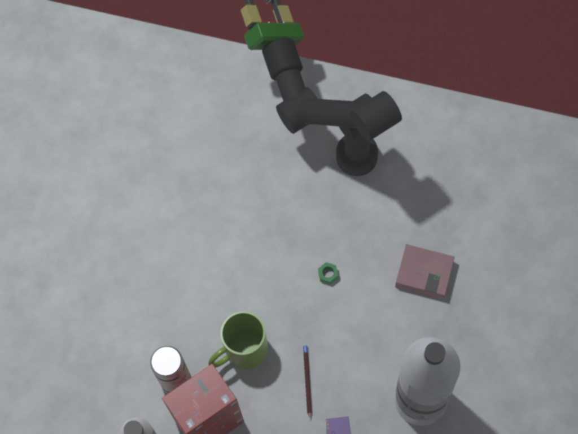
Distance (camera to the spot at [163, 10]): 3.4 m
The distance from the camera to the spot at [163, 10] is 3.4 m.
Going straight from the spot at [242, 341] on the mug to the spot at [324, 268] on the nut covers 0.2 m.
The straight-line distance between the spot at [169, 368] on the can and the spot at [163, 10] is 1.7 m.
